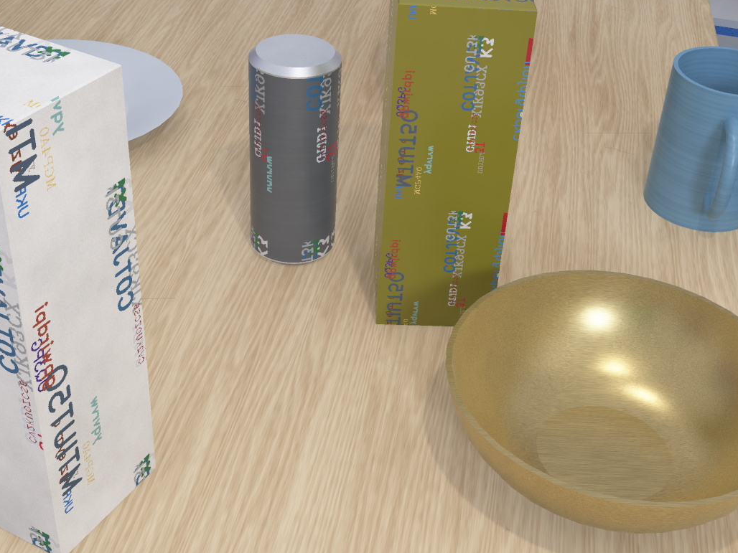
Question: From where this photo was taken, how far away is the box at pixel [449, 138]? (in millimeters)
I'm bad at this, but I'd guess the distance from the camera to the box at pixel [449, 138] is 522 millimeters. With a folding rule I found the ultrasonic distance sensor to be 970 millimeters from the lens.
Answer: 578 mm

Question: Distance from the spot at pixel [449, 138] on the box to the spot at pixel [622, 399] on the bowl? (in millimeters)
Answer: 169 mm

